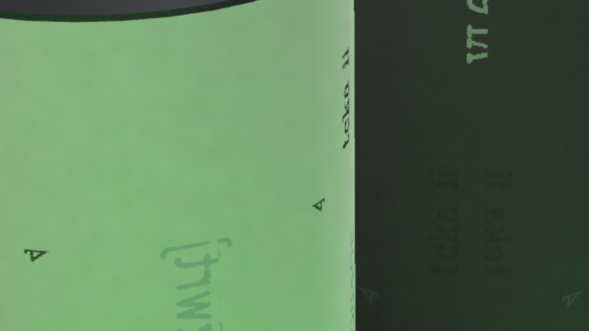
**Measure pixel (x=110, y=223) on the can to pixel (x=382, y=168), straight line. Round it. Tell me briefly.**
The distance is about 9 cm.

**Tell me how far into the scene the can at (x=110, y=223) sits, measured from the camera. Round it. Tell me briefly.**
42 cm, roughly.

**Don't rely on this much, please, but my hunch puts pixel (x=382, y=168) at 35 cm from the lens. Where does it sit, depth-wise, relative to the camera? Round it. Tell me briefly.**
It's roughly 51 cm from the lens.

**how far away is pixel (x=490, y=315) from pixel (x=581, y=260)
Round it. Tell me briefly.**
Looks like 2 cm.

